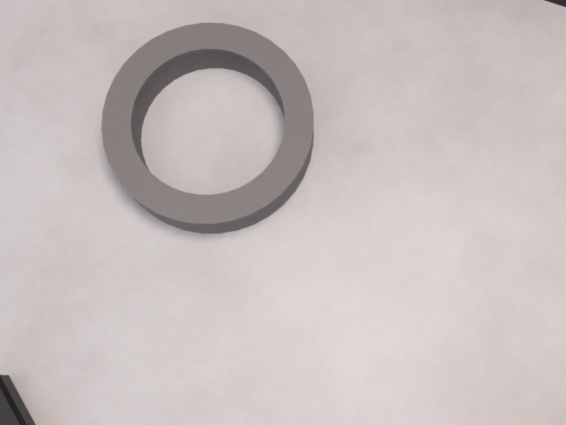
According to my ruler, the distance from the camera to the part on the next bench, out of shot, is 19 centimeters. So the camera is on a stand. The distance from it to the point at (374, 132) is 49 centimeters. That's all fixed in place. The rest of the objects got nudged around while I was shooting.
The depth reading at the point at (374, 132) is 49 centimeters.
